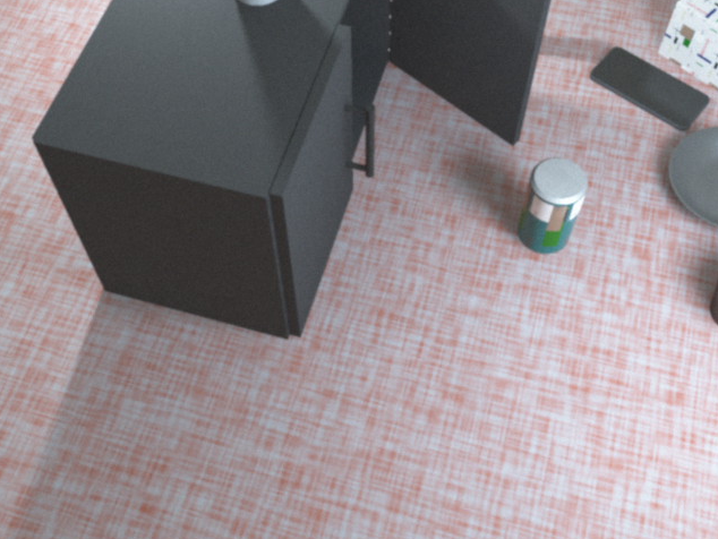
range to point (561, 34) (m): 1.393
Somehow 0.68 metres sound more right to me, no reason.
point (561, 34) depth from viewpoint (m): 1.393
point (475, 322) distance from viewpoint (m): 1.165
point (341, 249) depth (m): 1.215
